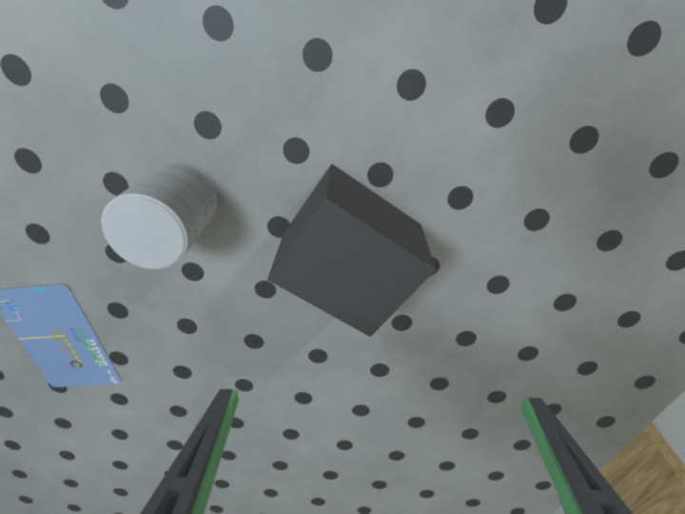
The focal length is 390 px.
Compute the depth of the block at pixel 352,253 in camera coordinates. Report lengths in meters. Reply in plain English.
That's 0.17 metres.
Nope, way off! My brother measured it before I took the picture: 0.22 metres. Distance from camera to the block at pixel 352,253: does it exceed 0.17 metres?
Yes
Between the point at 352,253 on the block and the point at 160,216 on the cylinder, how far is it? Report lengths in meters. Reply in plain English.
It comes to 0.11 metres.
